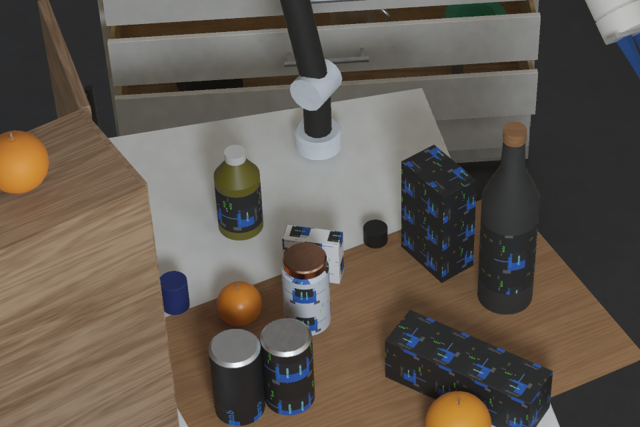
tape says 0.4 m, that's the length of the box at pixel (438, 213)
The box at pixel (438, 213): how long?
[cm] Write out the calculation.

Physical size = 40.0 cm (as stated)
Answer: 40.0 cm
